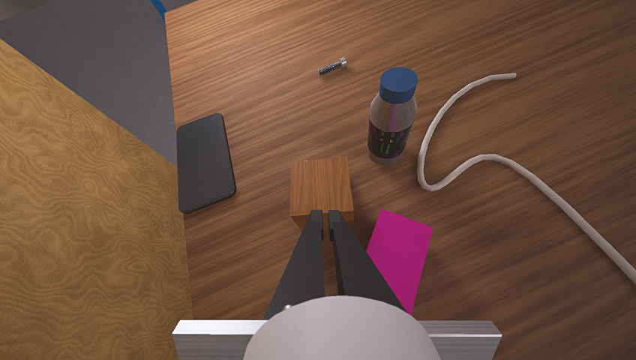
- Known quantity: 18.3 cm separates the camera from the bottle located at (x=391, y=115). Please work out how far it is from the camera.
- 18.3 cm
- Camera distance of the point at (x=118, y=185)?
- approximately 58.8 cm
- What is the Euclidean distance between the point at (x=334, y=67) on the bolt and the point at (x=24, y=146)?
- approximately 59.3 cm
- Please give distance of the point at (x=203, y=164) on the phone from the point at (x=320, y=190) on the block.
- approximately 17.1 cm
